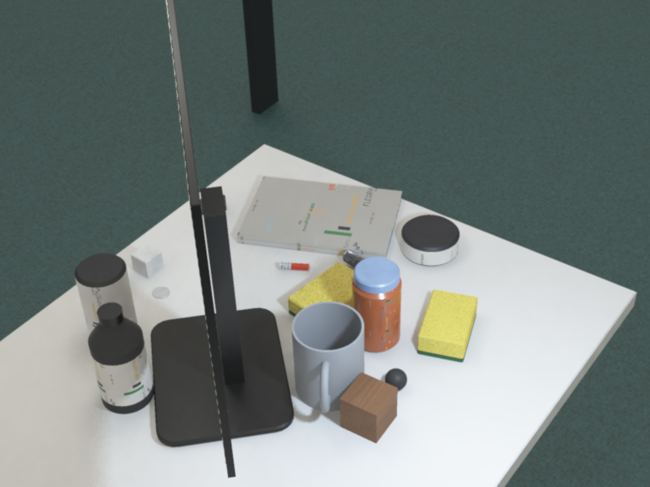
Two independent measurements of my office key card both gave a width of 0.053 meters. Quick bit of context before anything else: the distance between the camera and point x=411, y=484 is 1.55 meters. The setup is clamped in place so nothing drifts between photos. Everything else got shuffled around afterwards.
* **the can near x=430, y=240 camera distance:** 1.93 meters.
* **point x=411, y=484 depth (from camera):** 1.55 meters.
